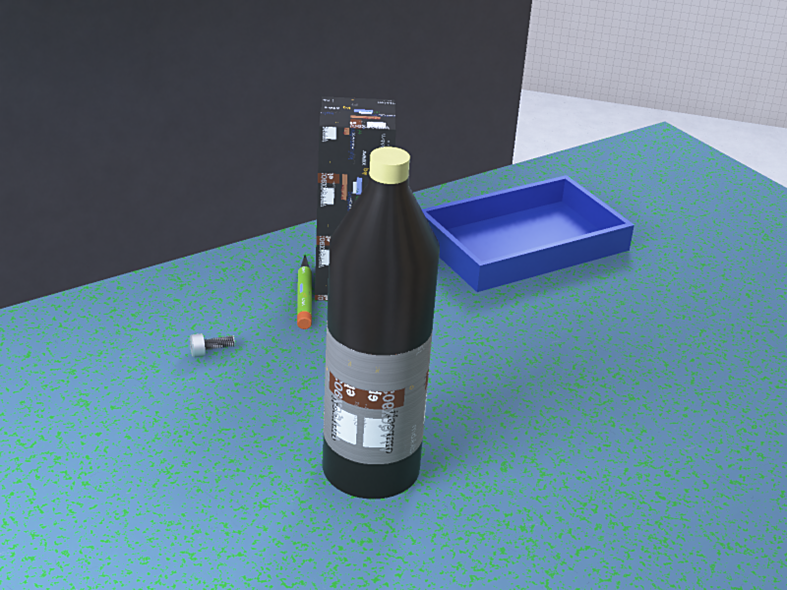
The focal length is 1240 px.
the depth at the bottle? 981 mm from the camera.
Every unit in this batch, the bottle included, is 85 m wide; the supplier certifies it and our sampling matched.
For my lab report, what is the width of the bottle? Roughly 85 mm. The 85 m figure must have the wrong number or unit.
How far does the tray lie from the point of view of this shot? It's 1471 mm away.
